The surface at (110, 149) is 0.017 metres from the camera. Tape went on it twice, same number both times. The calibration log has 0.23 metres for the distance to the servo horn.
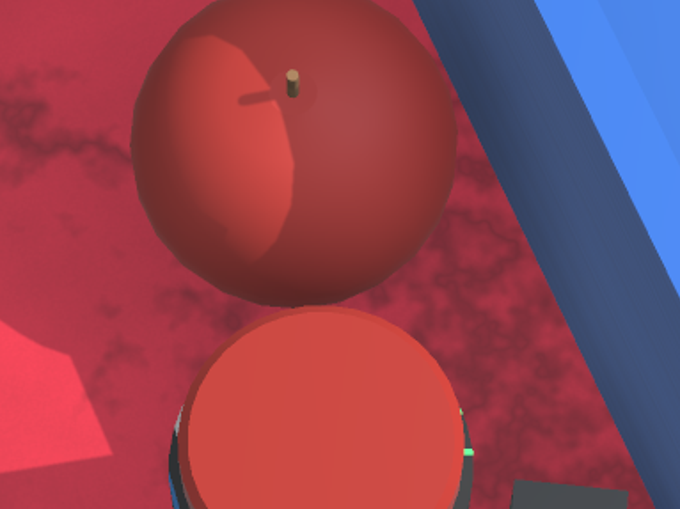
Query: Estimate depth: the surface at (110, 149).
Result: That 0.017 metres doesn't fit this picture. I'd estimate 0.895 metres.
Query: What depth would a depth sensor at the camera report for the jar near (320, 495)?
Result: 0.771 metres
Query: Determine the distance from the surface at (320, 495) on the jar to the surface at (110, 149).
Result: 0.151 metres
